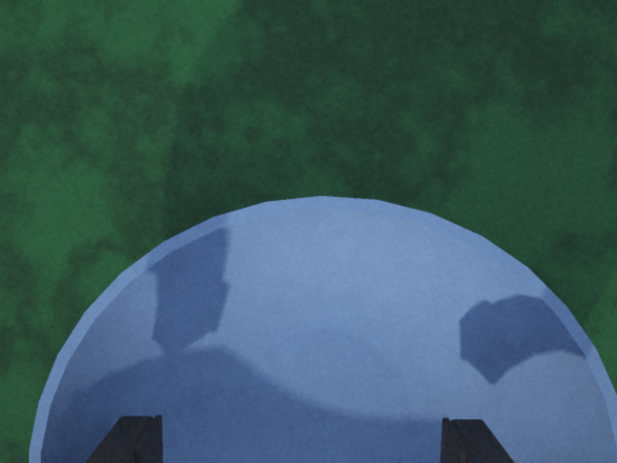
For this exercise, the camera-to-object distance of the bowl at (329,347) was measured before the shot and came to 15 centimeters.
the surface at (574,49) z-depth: 14.4 centimeters
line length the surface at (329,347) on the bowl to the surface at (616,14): 14.4 centimeters
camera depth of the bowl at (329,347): 15 centimeters
